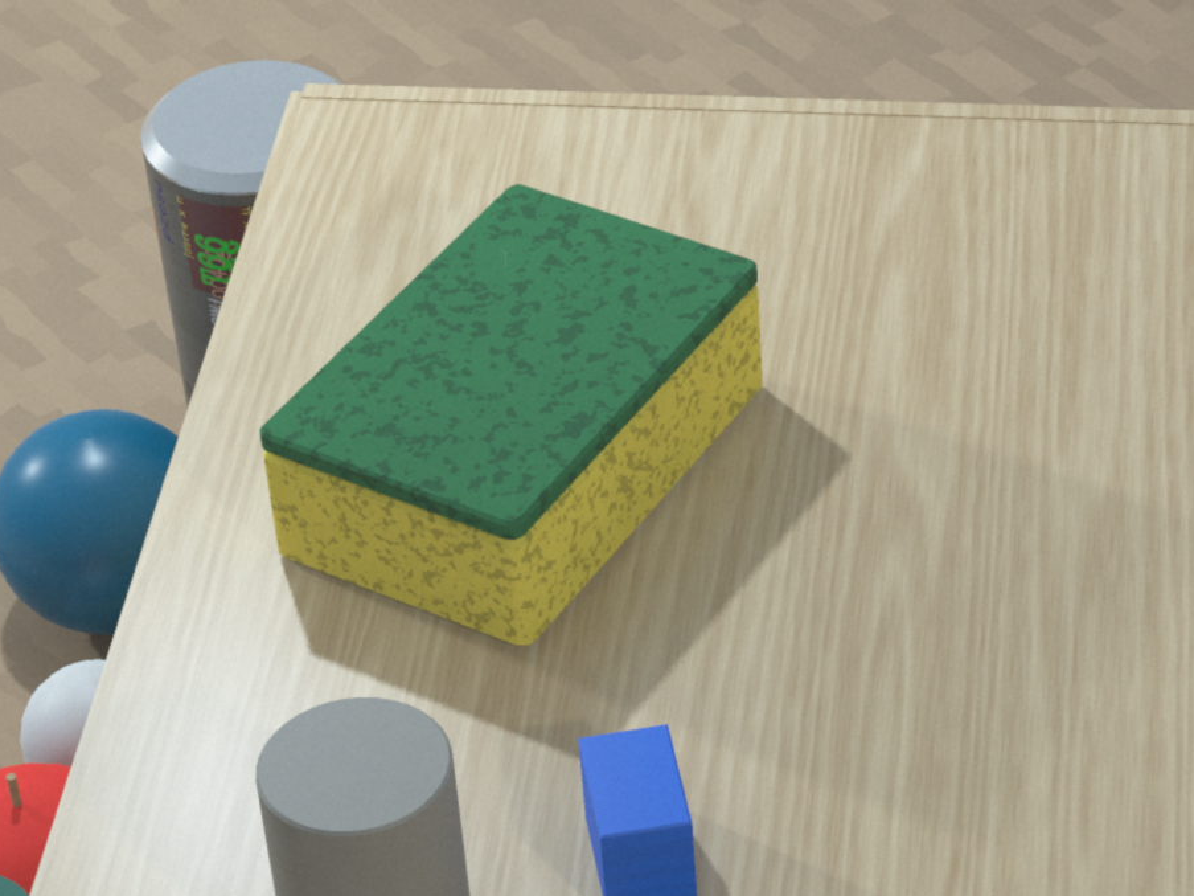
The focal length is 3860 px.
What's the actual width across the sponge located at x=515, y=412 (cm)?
8.1 cm
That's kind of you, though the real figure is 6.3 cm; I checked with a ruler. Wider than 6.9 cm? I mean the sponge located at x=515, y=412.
no
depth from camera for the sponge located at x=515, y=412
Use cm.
69.8 cm
